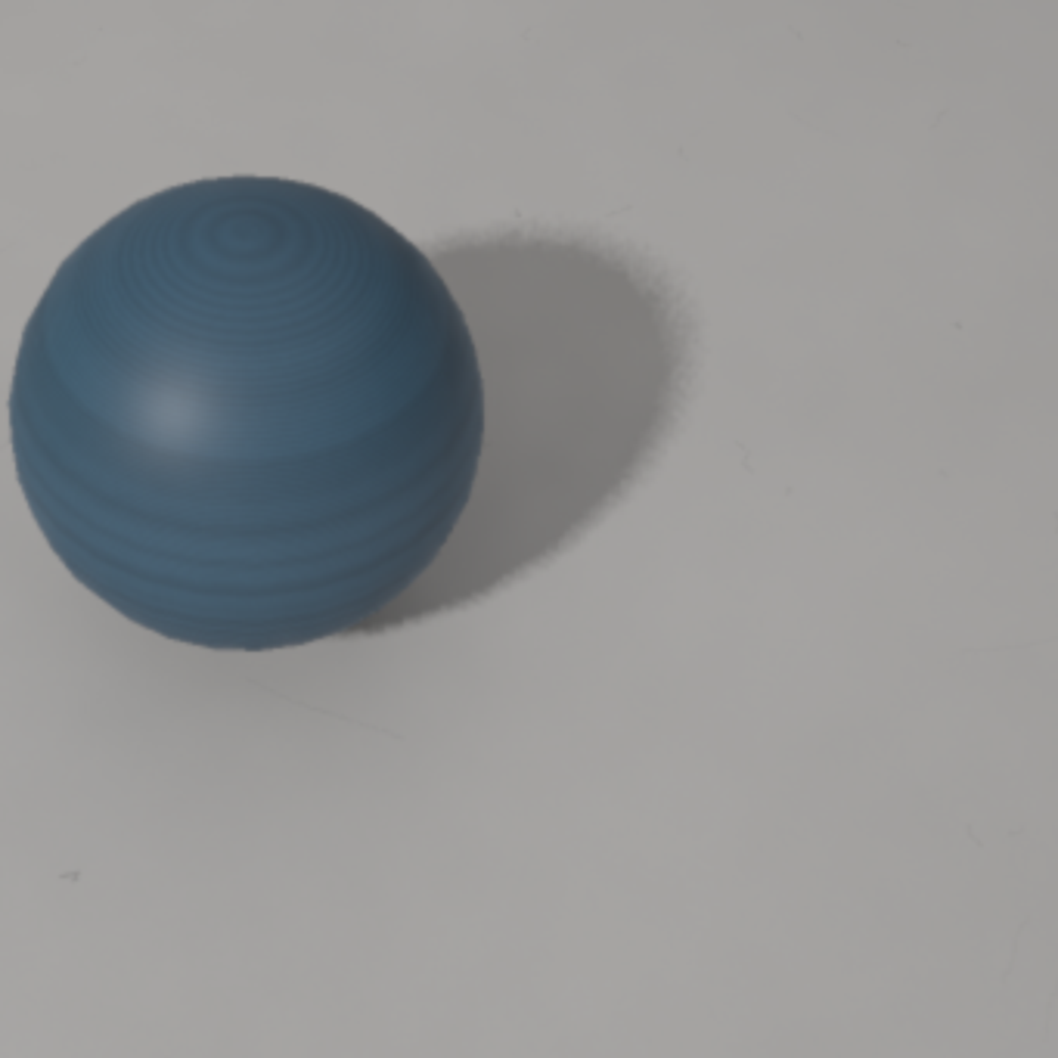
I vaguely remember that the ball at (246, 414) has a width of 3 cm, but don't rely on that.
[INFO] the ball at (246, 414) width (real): 5 cm
